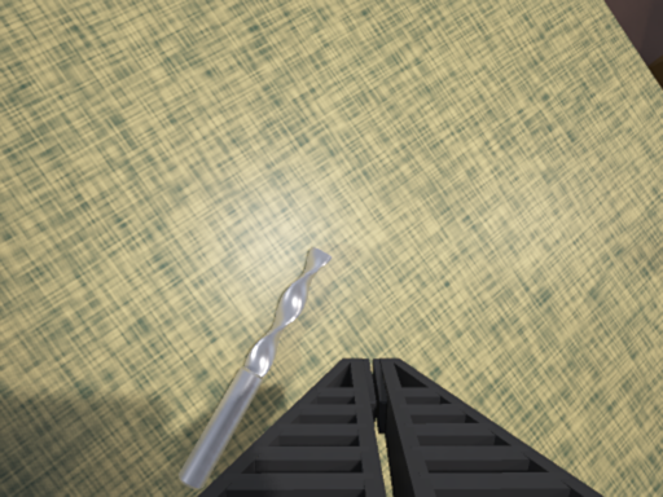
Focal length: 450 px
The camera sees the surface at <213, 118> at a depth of 0.185 meters.
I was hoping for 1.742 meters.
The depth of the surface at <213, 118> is 0.185 meters.
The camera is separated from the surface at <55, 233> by 0.164 meters.
